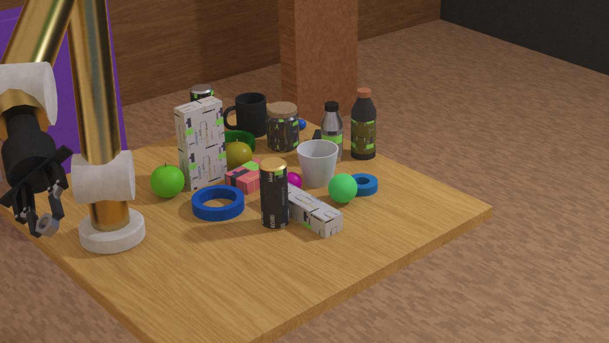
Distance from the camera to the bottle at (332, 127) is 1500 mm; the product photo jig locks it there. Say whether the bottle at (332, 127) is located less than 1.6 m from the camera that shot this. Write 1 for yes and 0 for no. 1
